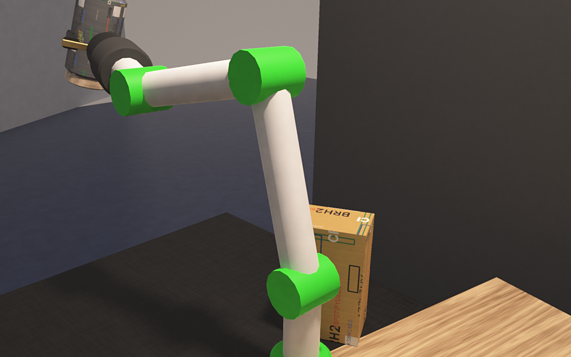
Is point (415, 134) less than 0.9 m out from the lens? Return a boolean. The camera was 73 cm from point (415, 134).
true
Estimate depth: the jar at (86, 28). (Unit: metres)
Measured from the camera, the jar at (86, 28) is 0.557 m away.
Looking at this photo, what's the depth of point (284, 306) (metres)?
The distance between the lens and point (284, 306) is 0.39 m.
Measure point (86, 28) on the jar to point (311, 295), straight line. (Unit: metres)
The distance from point (86, 28) on the jar to point (311, 295) is 0.386 m.
